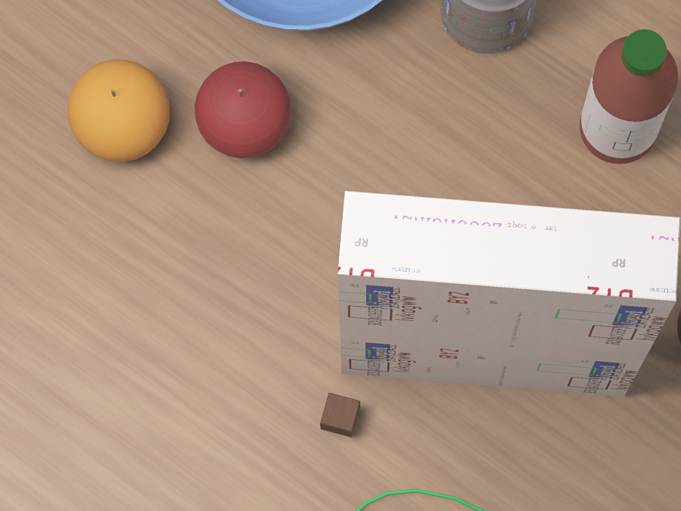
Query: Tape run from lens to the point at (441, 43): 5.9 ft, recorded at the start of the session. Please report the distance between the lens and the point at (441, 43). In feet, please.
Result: 5.9
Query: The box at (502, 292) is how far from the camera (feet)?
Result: 4.8
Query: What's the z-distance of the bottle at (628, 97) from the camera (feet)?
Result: 5.4
